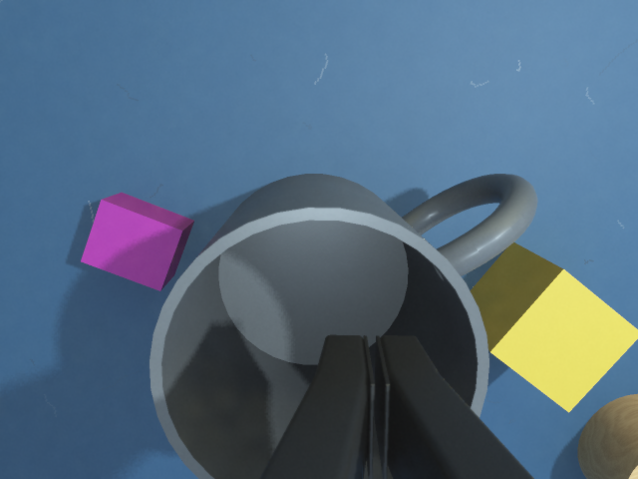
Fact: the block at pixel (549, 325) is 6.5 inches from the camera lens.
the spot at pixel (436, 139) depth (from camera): 7.6 inches
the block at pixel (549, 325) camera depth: 6.5 inches
